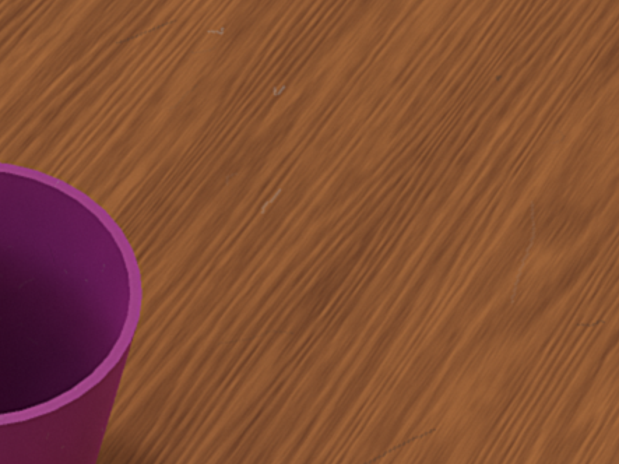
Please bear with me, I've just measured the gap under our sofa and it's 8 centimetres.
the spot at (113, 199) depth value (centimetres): 78
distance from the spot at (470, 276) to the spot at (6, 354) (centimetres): 16
